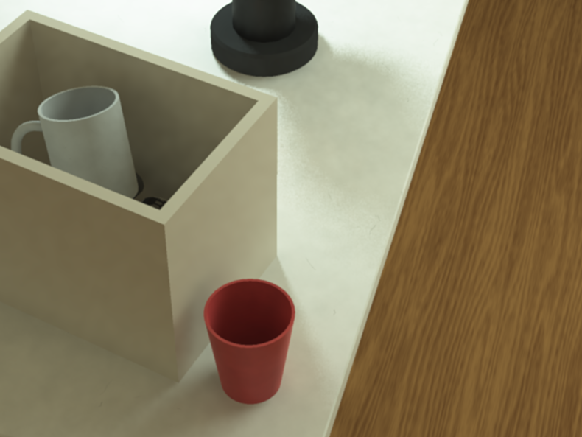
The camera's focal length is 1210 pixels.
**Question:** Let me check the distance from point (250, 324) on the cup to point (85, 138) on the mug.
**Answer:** 24.1 centimeters.

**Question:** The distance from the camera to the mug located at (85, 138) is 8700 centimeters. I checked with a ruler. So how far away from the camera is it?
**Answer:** Roughly 116.4 centimeters. The 8700 centimeters figure must have the wrong number or unit.

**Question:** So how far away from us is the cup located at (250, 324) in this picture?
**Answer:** 119.6 centimeters.

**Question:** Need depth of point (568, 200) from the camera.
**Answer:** 245.8 centimeters.

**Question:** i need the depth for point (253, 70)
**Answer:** 154.2 centimeters.

